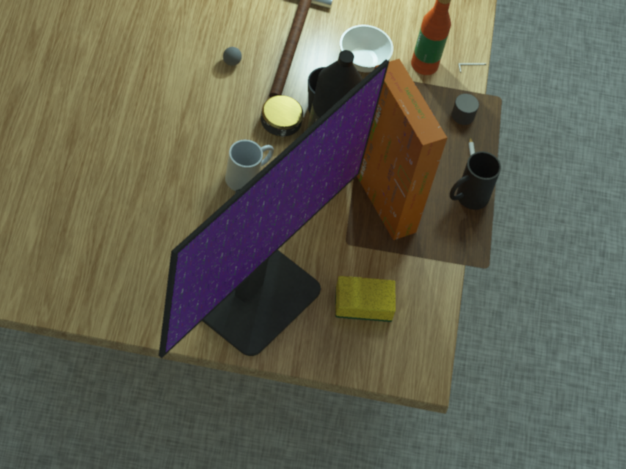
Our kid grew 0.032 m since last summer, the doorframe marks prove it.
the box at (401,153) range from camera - 3.35 m
